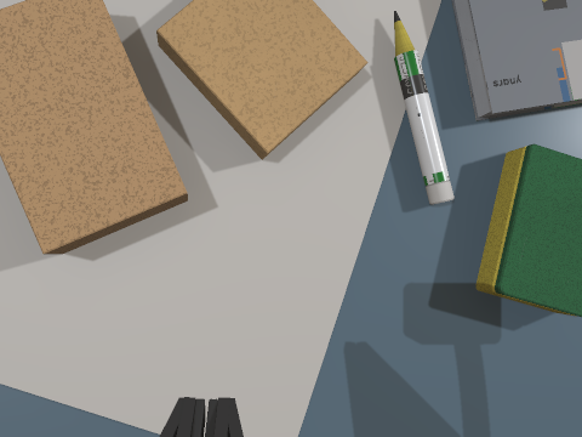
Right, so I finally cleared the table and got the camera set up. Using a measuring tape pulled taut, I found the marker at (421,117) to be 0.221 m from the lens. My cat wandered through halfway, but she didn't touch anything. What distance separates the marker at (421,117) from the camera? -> It's 0.221 m, as stated.
